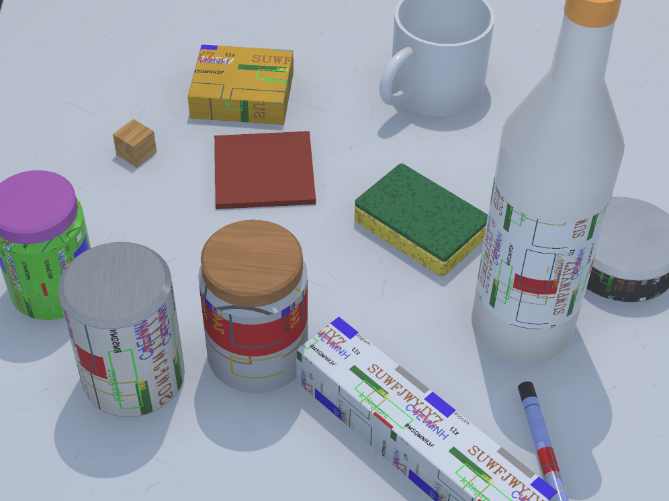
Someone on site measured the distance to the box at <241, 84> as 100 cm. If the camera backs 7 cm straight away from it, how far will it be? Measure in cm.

107 cm

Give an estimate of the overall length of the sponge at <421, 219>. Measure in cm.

~9.4 cm

